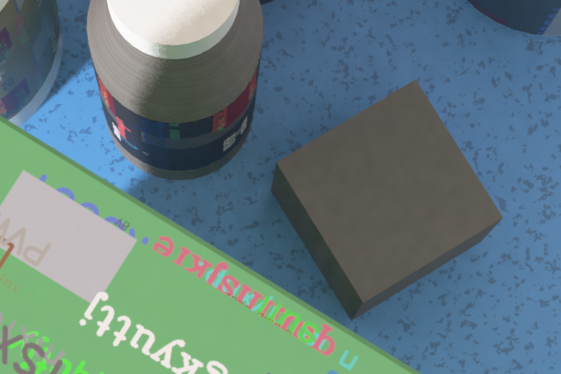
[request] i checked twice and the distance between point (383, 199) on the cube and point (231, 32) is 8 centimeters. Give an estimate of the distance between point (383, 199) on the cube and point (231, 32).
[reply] 8 centimeters
